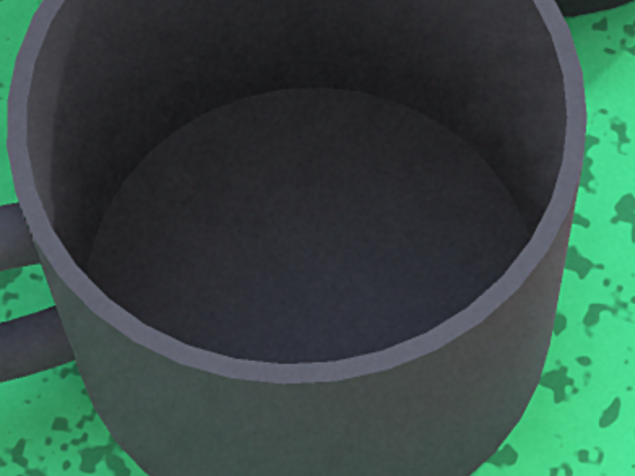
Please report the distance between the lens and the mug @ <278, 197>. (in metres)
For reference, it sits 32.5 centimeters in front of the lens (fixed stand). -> 0.325 metres.
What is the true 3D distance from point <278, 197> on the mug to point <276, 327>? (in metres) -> 0.019 metres
